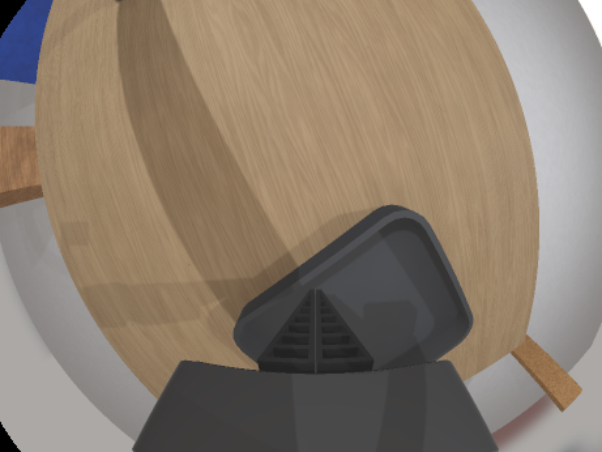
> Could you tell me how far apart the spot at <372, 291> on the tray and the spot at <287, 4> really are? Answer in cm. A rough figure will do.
roughly 31 centimetres
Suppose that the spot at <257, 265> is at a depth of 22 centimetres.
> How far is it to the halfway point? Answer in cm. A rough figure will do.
Going by the figure you gave, it's 11 centimetres.
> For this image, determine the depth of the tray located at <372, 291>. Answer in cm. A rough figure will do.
The camera is 22 centimetres from the tray located at <372, 291>.
